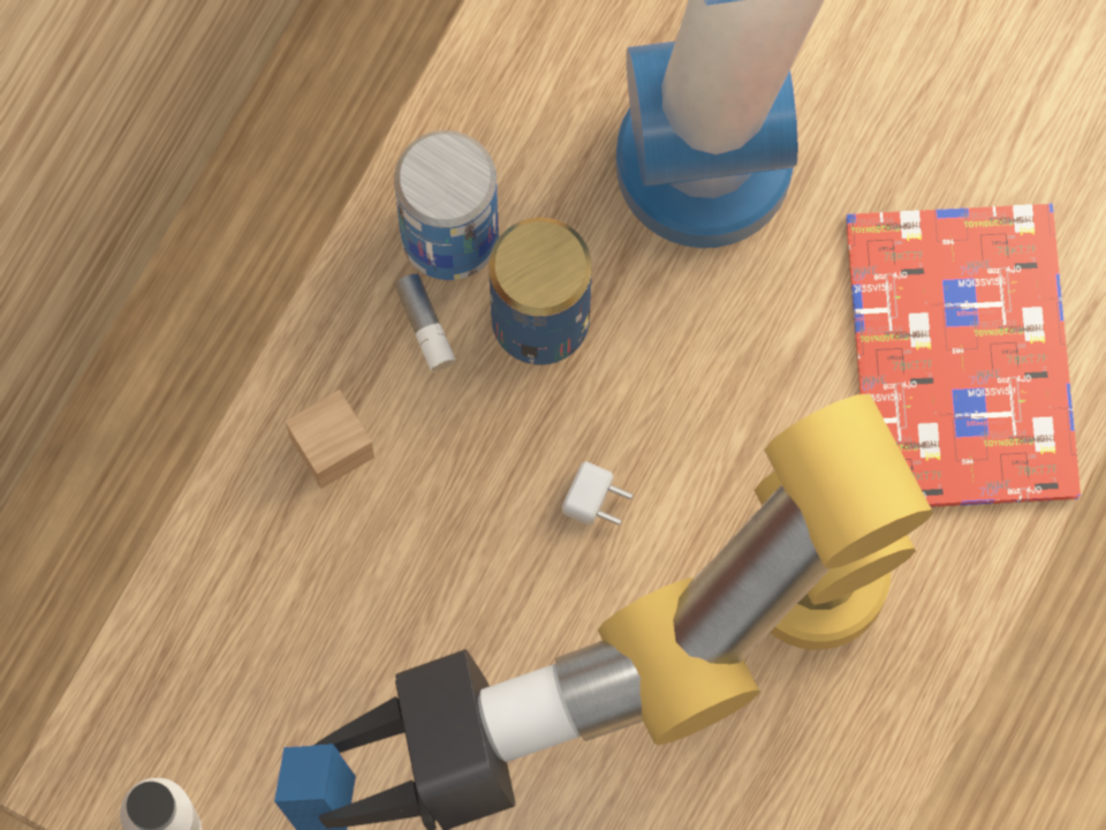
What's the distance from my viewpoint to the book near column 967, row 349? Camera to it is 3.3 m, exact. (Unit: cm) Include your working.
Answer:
Distance = 330.0 cm (as stated)
So the depth is 330.0 cm.
